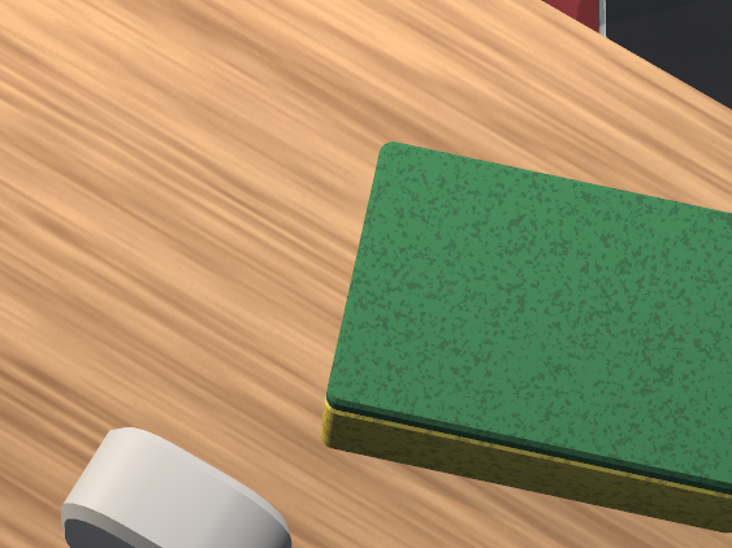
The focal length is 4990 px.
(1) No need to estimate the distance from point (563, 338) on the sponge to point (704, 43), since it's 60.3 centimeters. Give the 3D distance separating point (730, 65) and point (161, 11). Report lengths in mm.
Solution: Approximately 563 millimetres
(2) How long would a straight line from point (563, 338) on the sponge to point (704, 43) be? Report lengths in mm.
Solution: 603 millimetres
